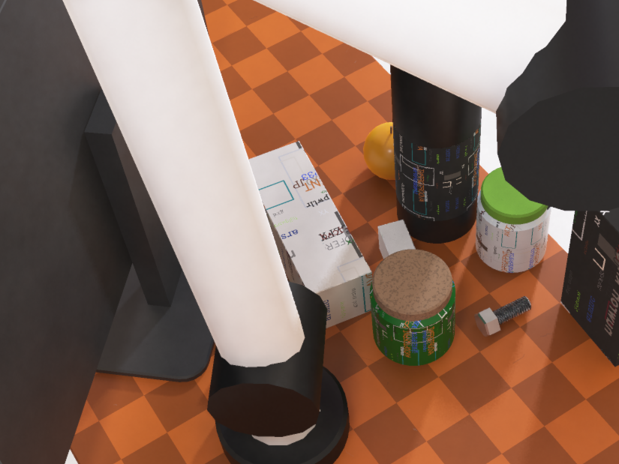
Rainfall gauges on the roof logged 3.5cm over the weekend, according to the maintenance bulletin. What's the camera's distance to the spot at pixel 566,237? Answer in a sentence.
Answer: Its depth is about 231.5cm.
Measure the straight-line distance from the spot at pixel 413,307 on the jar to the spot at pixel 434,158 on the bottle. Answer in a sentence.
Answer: My estimate is 15.4cm.
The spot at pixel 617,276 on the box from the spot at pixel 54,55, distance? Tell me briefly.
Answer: Somewhere around 52.8cm.
